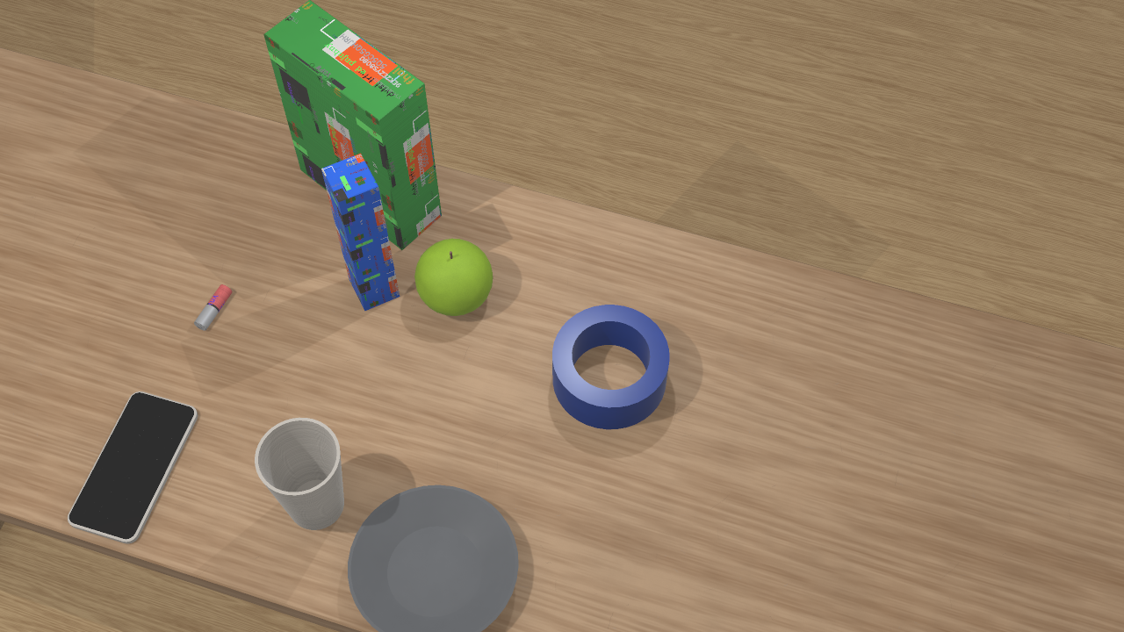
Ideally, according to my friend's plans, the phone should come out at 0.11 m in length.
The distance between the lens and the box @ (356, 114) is 1.28 m.
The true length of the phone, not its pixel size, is 0.15 m.
